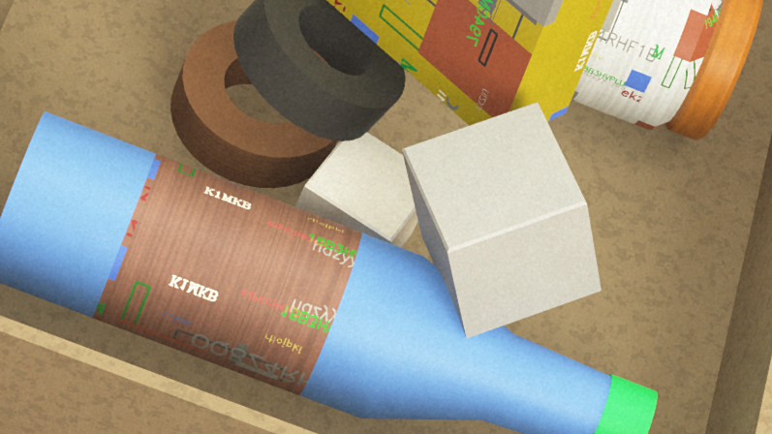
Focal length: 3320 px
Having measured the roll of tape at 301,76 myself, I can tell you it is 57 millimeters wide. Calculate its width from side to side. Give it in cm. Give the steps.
Real span = 5.7 cm (as stated)
So the width is 5.7 cm.
